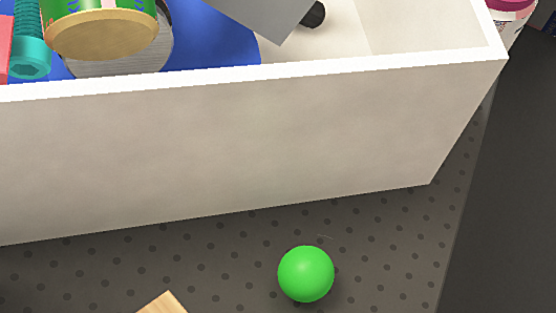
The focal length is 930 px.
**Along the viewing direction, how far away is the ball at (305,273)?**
0.637 meters.

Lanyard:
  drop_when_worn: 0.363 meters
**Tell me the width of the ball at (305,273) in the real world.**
0.038 meters.

